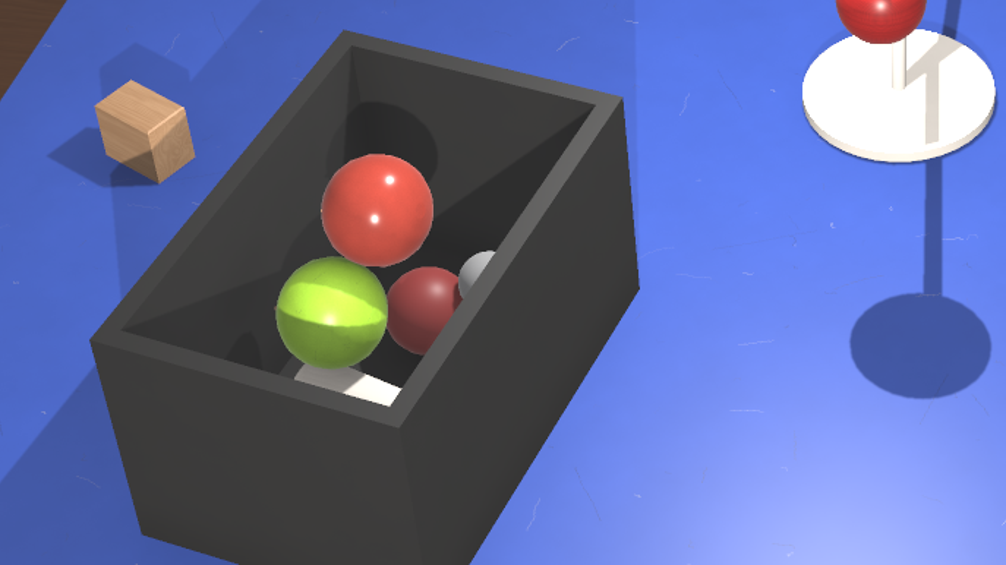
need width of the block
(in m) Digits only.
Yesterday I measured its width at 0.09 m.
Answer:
0.09
